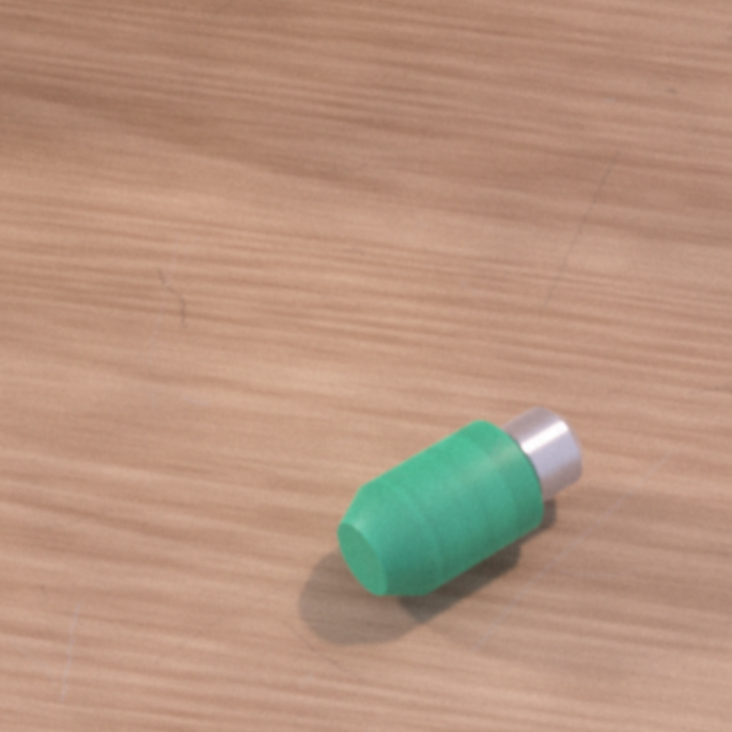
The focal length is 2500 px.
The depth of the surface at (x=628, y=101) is 20.8 inches.
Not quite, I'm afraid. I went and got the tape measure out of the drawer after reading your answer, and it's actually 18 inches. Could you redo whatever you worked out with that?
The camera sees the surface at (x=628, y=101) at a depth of 18 inches.
